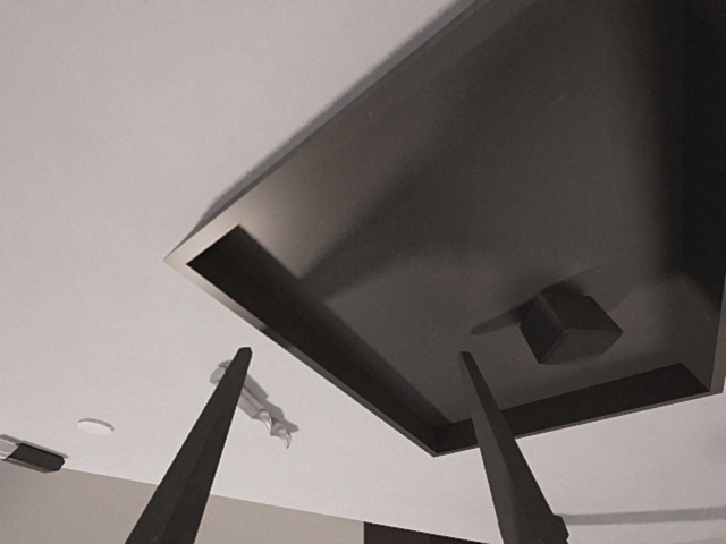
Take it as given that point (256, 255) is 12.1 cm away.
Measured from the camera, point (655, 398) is 16.2 cm away.
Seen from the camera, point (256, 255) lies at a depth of 12.1 cm.
